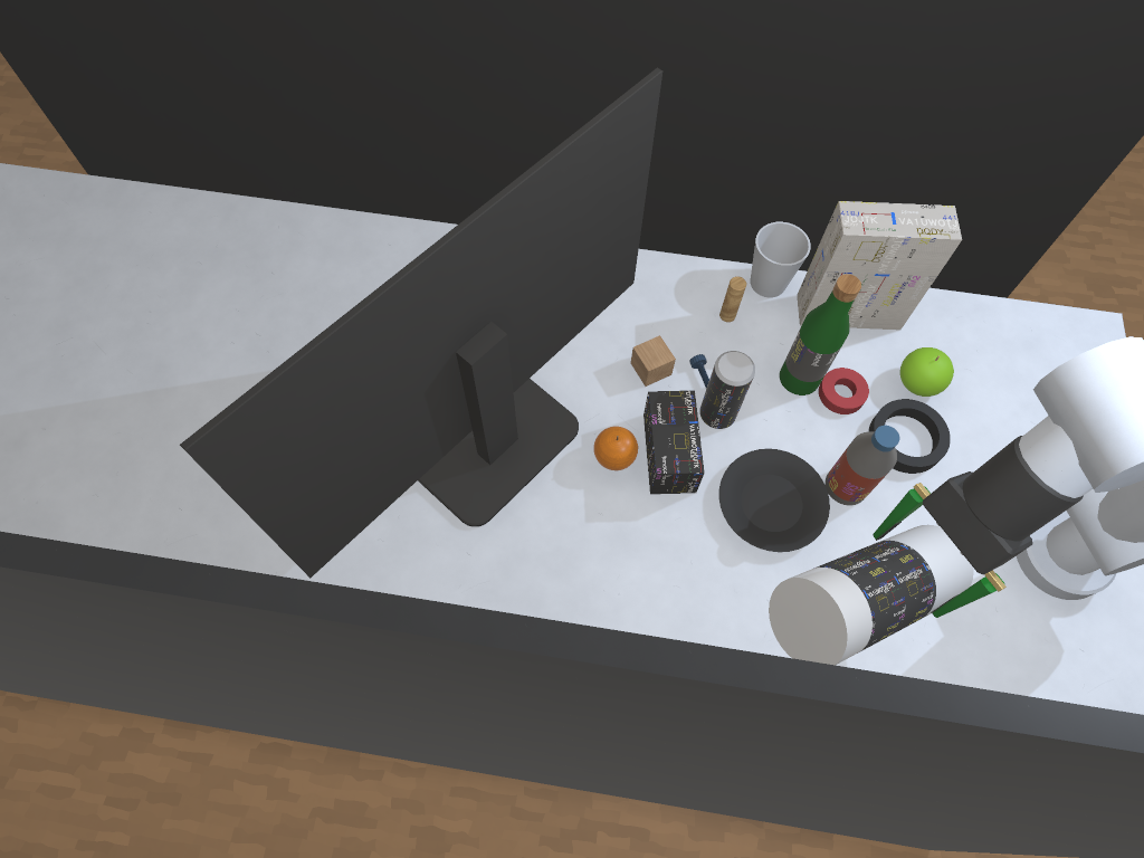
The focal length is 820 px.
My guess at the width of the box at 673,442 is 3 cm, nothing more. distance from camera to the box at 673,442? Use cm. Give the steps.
Actual span: about 7.1 cm
Edges: (645, 444), (699, 439)
Span in pixels = sqrt((699 - 645)^2 + (444 - 439)^2) = 54 px
Depth = focal length * actual span / span in pixels = 820 * 7.1 / 54 = 107.8 cm
